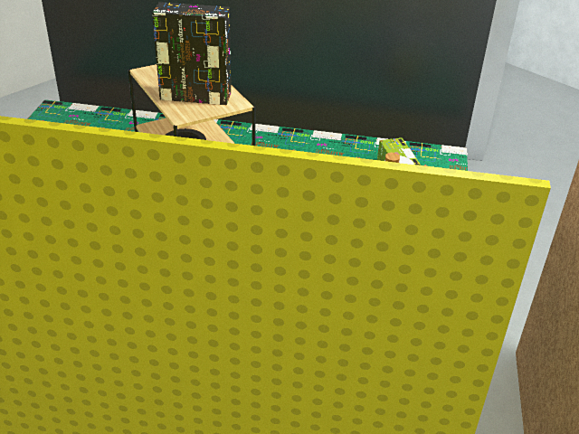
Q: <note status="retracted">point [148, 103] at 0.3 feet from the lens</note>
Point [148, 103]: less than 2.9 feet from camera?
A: no
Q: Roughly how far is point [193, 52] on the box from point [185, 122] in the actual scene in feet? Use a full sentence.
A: Measured in 3D, the distance from point [193, 52] on the box to point [185, 122] is 0.5 feet.
